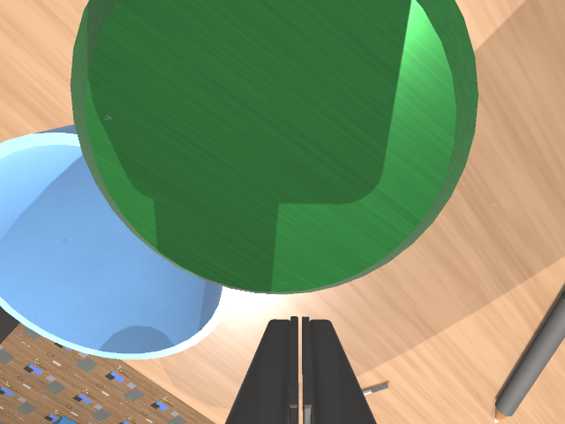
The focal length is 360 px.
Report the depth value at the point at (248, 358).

0.261 meters

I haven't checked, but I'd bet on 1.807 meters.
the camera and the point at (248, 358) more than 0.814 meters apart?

No

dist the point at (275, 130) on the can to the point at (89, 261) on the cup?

0.131 meters

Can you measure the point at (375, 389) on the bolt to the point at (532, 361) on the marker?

0.105 meters

